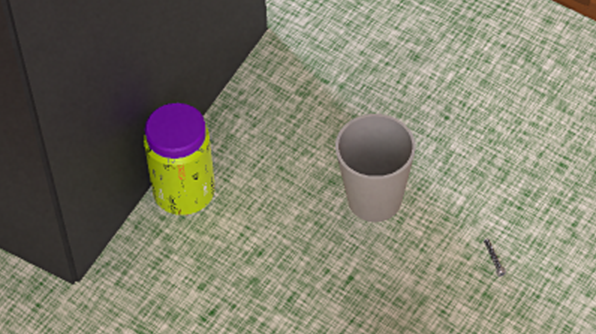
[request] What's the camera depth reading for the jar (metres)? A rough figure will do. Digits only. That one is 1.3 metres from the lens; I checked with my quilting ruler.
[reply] 1.3
